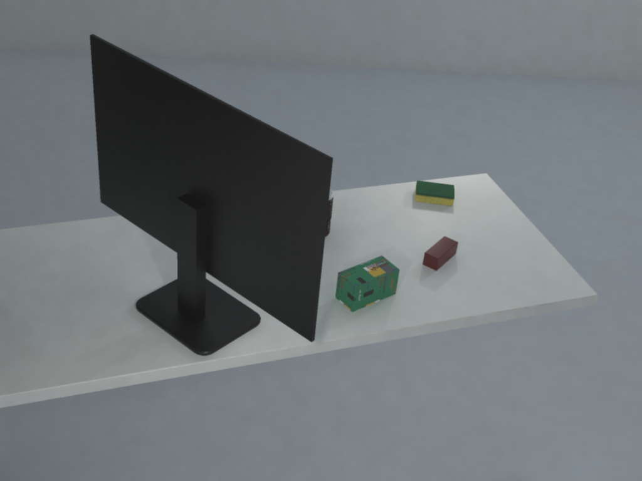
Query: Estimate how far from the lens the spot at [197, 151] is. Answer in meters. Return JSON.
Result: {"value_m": 1.67}
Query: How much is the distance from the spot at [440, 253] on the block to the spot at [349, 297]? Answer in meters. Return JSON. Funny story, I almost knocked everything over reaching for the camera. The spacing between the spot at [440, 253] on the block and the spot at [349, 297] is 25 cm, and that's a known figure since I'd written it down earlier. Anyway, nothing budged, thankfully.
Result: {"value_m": 0.25}
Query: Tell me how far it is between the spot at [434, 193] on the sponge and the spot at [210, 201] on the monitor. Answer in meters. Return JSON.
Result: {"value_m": 0.71}
